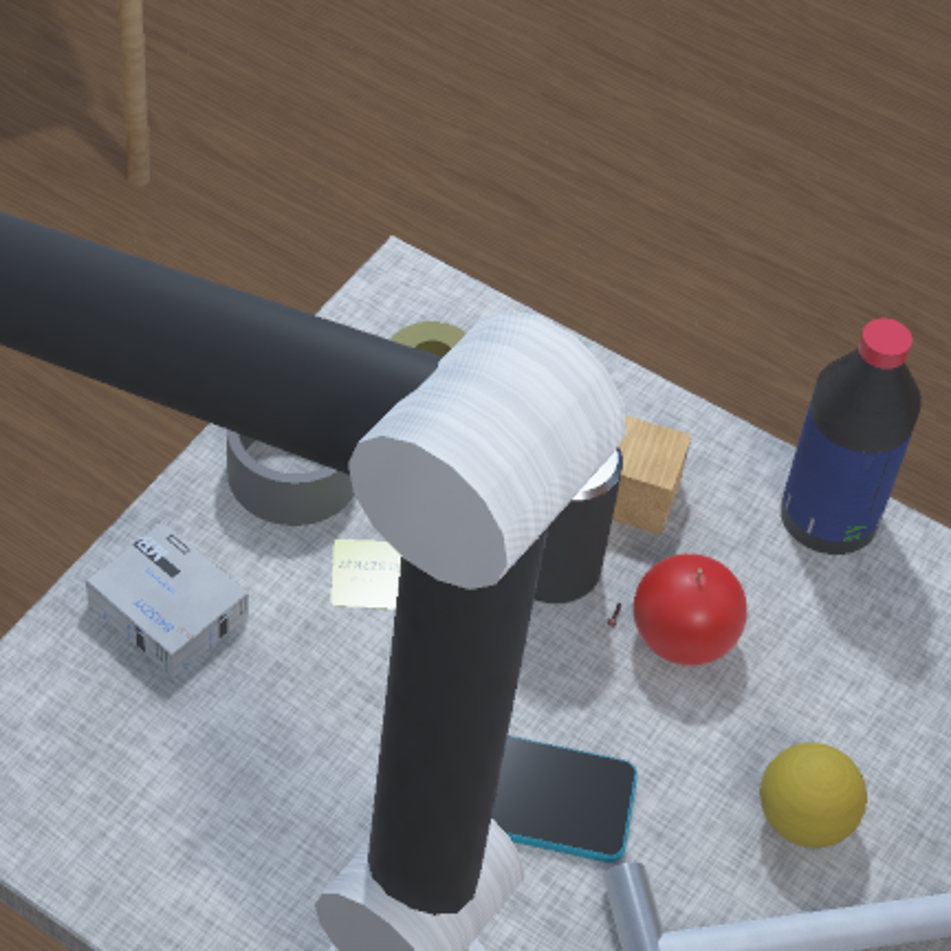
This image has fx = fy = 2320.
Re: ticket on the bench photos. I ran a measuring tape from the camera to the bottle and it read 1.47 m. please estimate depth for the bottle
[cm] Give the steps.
Distance ≈ 147.0 cm, as given
No estimate is needed, so the answer is 147.0 cm.
